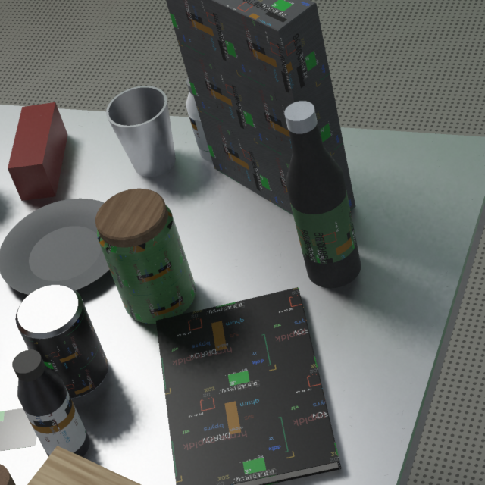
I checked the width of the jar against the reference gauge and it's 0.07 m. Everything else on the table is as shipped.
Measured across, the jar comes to 0.07 m.
